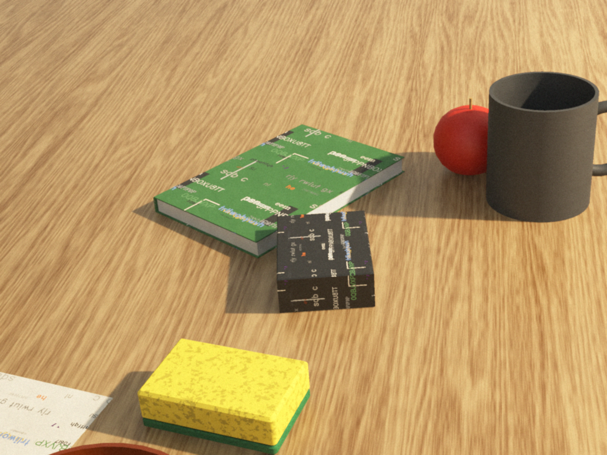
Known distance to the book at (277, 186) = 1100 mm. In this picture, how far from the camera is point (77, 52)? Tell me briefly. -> Depth: 1612 mm.
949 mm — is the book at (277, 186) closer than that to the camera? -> Nope
